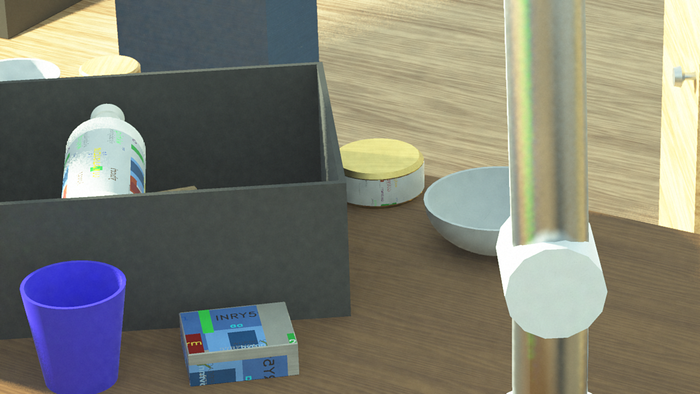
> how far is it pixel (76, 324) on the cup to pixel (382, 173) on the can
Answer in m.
0.41 metres.
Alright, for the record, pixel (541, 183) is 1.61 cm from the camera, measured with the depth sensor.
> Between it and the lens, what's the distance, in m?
About 1.61 metres, going by the photo. Is 1.61 cm a typo?
